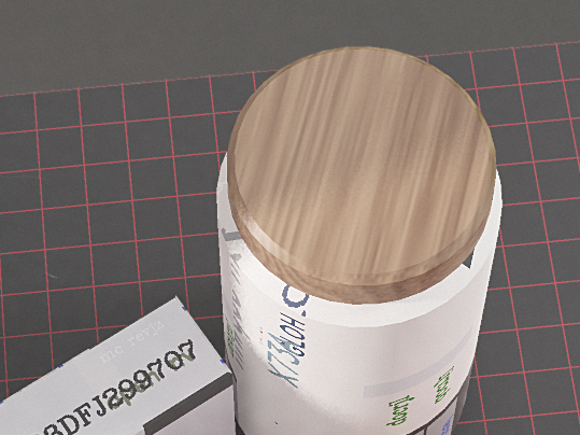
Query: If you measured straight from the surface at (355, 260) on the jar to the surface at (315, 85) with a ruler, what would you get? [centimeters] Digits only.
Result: 4.8
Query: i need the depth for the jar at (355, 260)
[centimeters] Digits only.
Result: 53.6
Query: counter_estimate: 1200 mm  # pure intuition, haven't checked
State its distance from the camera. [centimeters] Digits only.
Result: 53.6
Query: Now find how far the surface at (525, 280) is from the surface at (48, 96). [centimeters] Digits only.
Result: 16.2
